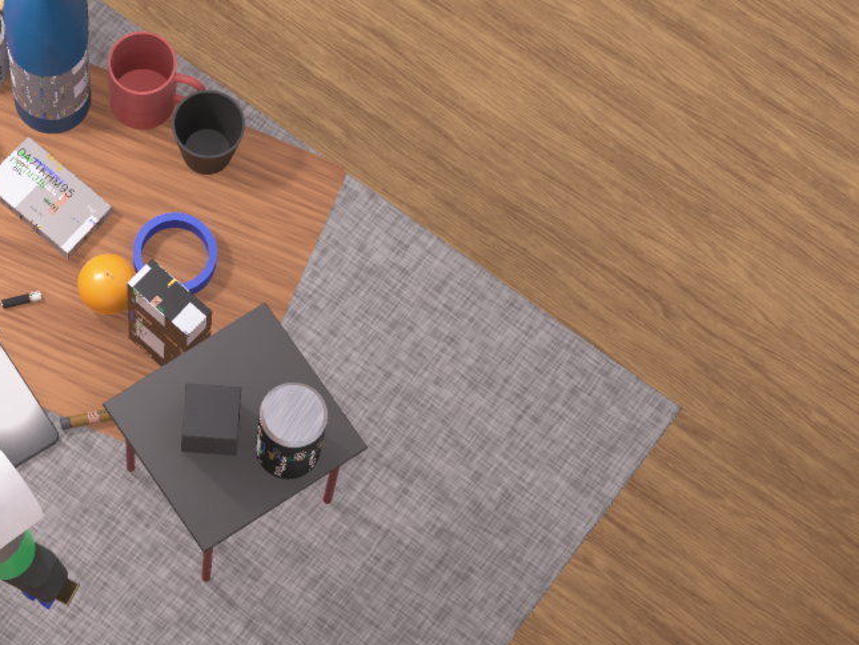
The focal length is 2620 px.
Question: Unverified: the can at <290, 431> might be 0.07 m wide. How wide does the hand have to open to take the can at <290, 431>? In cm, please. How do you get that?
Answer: Distance from the camera ≈ 253.2 cm
Edge pixels: (259, 426), (322, 435)
Span in the image = √((322 − 259)² + (435 − 426)²) = 64 px
Real span = distance from the camera × span in the image ÷ focal length = 253.2 × 64 ÷ 2620 = 6.2 cm
